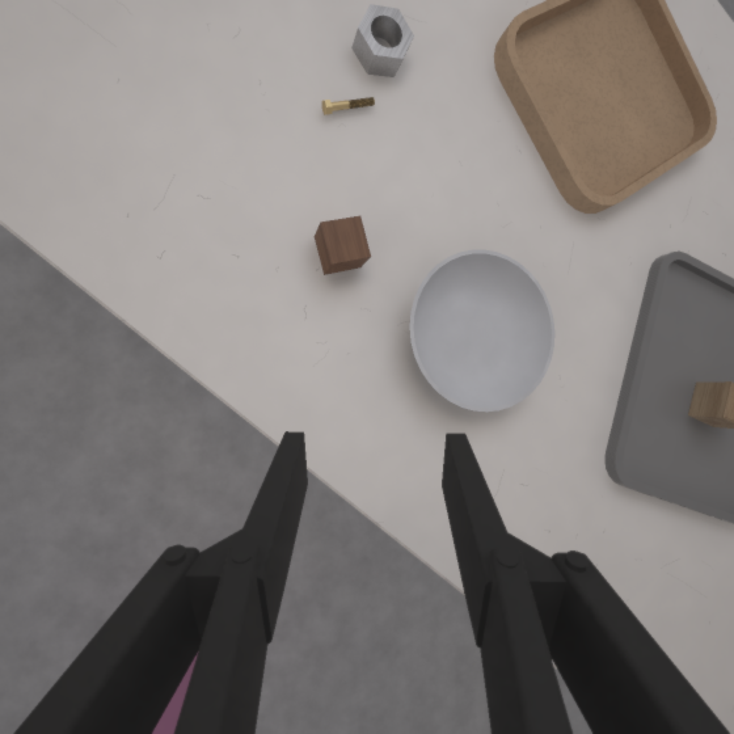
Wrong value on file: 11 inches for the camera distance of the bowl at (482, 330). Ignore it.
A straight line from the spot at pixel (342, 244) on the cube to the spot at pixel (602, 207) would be 10 inches long.
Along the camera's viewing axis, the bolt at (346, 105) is 13 inches out.
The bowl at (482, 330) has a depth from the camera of 14 inches.
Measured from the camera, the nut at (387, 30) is 13 inches away.
